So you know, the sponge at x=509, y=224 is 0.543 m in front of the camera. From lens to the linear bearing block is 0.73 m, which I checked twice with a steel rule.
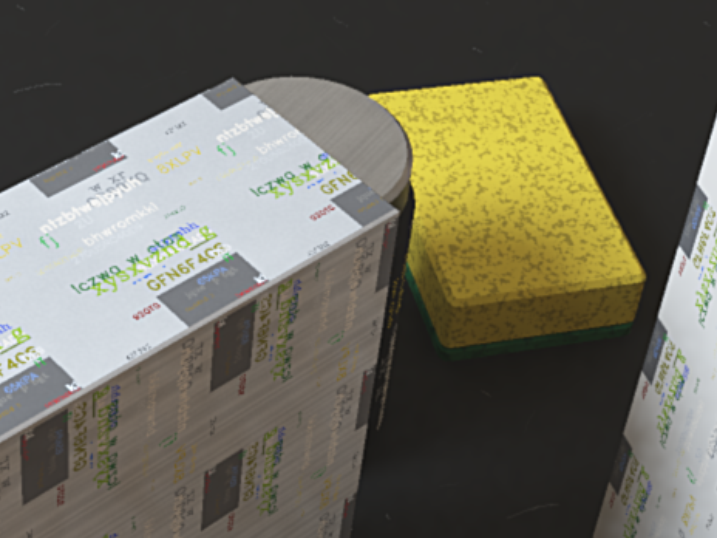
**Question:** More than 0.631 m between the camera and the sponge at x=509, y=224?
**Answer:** no

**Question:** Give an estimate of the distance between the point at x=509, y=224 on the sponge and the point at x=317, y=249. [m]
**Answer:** 0.205 m

